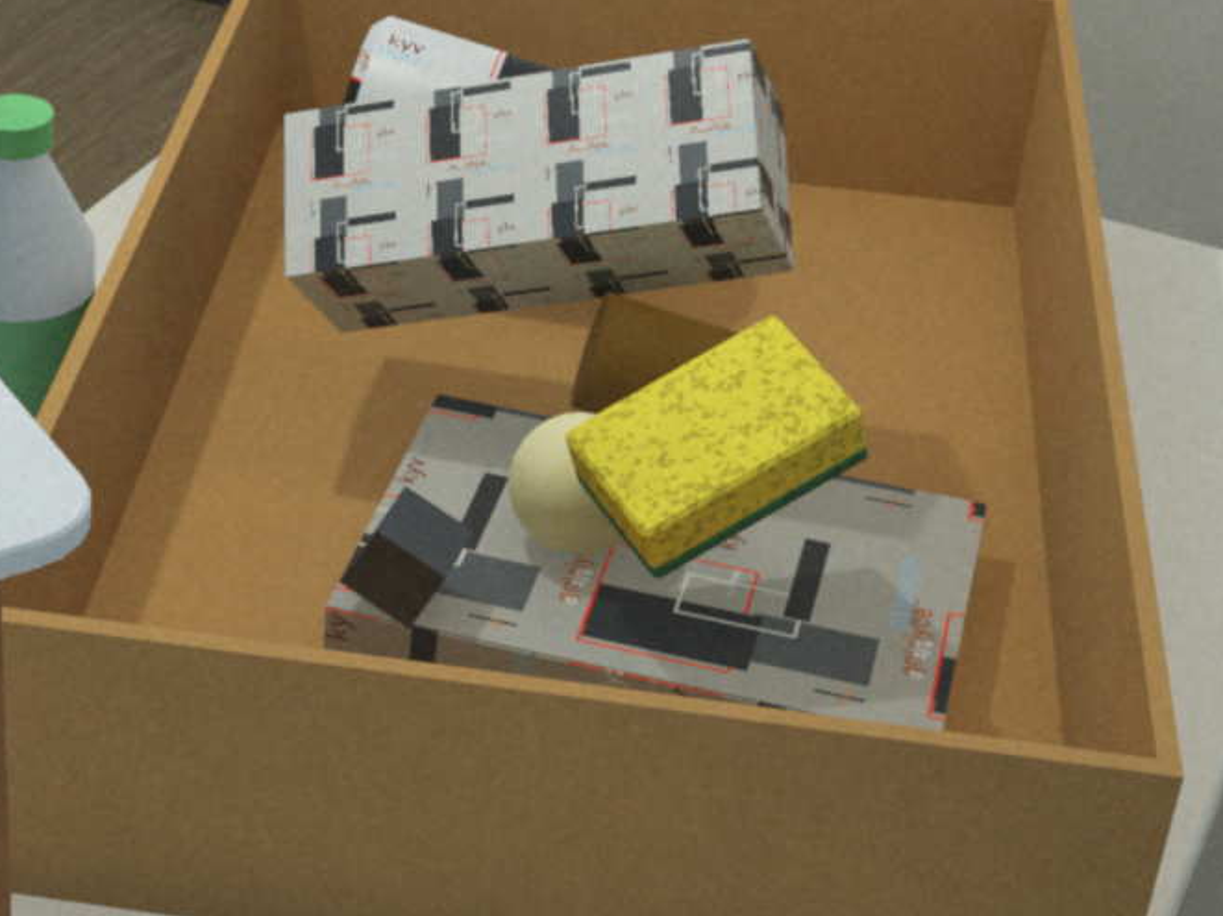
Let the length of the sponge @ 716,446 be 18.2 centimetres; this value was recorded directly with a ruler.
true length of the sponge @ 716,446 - 18.2 centimetres.
